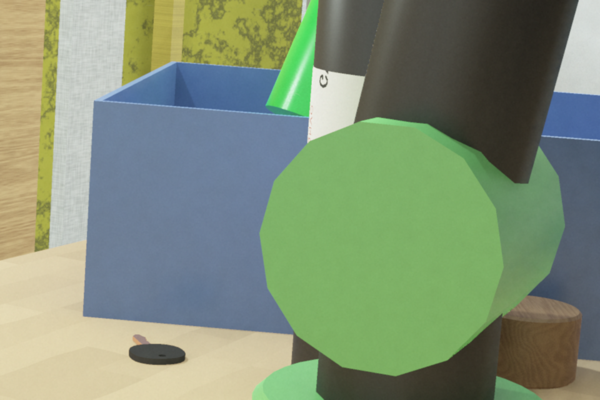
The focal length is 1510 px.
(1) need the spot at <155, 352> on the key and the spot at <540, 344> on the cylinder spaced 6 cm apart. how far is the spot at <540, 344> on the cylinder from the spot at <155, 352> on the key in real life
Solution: Around 19 cm
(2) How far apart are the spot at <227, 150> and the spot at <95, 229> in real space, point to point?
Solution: Around 8 cm
